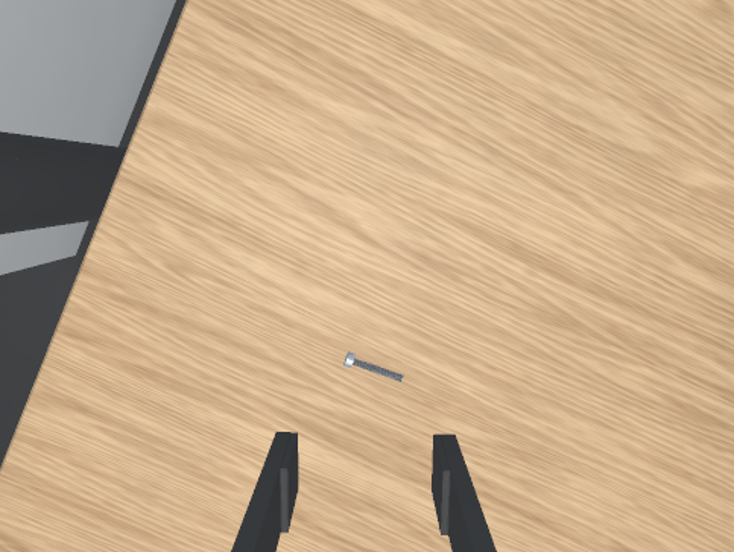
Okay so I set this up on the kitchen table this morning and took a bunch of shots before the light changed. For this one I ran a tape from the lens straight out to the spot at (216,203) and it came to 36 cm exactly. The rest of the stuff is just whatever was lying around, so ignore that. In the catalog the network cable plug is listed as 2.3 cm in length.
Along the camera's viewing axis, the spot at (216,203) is 36 cm out.
